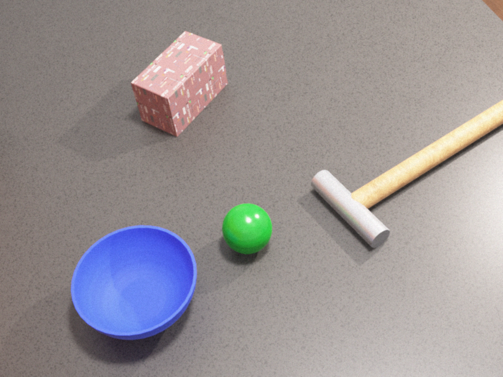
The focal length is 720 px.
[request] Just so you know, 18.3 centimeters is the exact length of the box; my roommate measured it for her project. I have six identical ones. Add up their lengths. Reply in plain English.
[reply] That comes to 109.8 centimeters.
